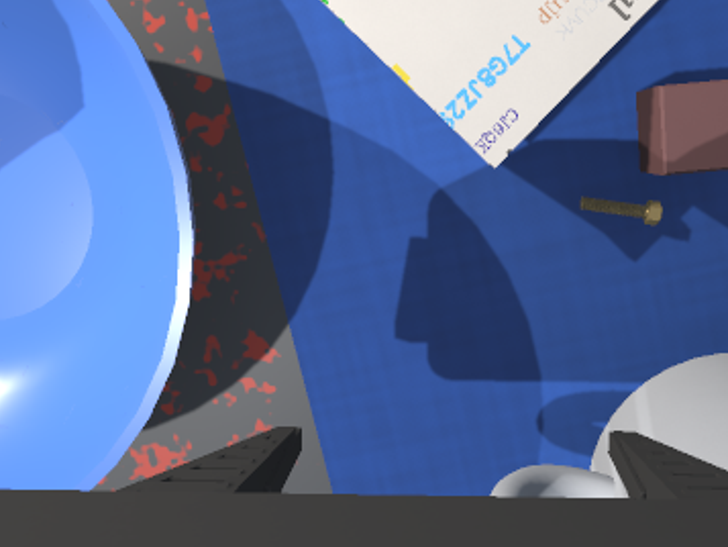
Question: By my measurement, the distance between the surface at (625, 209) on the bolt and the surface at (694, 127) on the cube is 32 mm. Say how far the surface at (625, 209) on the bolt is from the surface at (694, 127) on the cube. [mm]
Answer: The answer is 32 mm.

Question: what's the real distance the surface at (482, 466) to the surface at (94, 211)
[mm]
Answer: I get 142 mm.

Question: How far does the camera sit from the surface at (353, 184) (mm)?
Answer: The depth is 194 mm.

